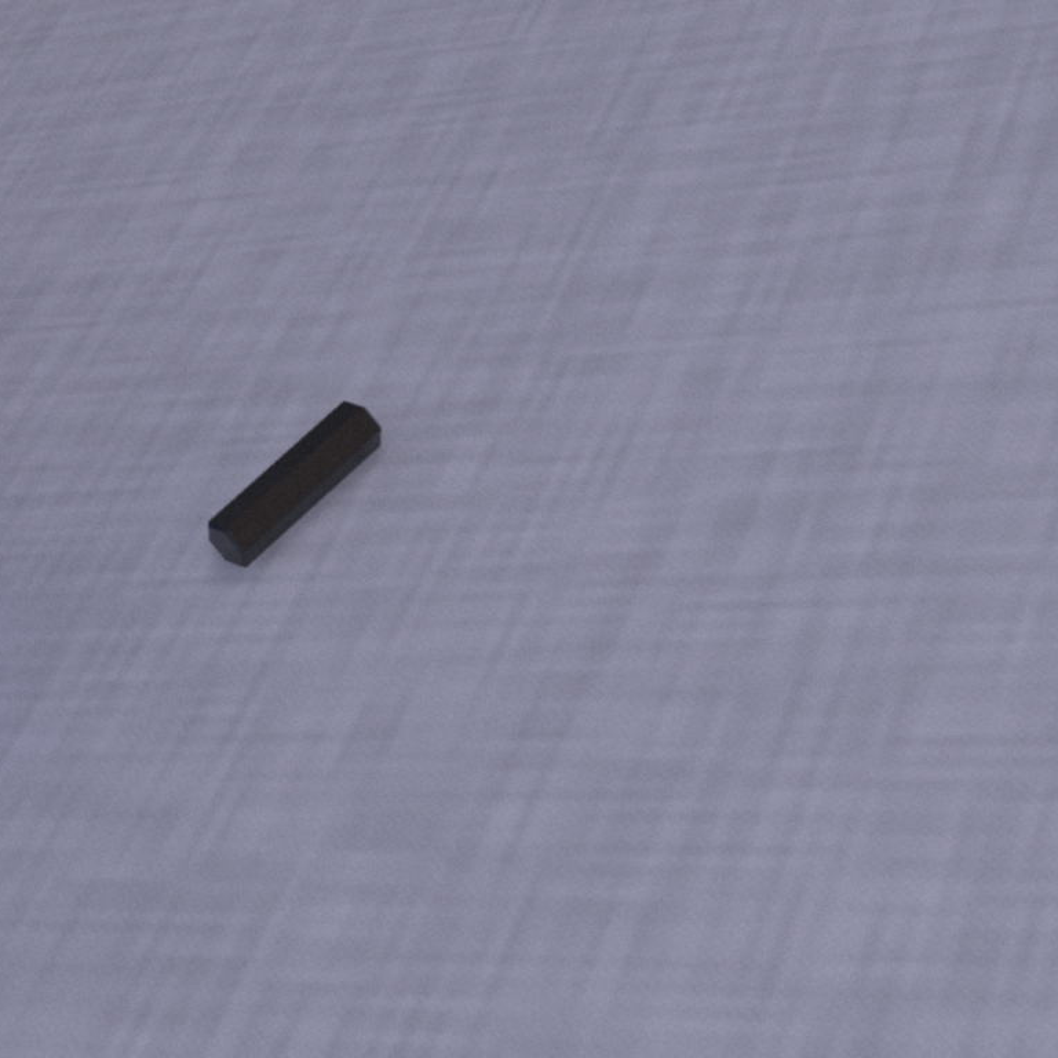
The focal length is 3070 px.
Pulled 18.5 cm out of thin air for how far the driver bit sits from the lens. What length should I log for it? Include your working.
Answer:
Depth: about 47.5 cm
Edges: (219, 551), (370, 414)
Apparent size = sqrt((370 - 219)^2 + (551 - 414)^2) = 204 px
Actual size = depth * apparent size / focal length = 47.5 * 204 / 3070 = 3.2 cm
